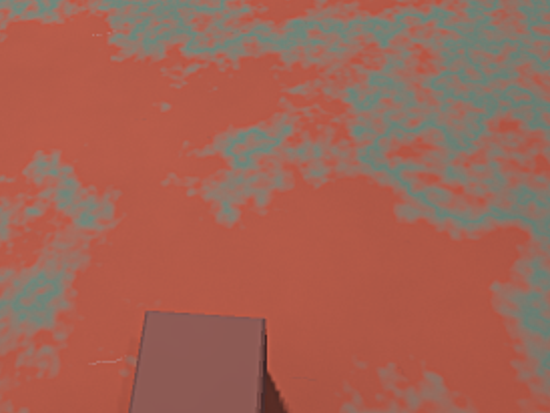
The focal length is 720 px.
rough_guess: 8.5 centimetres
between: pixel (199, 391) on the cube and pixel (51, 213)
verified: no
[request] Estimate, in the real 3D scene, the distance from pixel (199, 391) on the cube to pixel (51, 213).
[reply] From pixel (199, 391) on the cube to pixel (51, 213) it is 11.1 centimetres.
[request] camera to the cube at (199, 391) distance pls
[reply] Relative to the camera, the cube at (199, 391) sits at a depth of 18.8 centimetres.
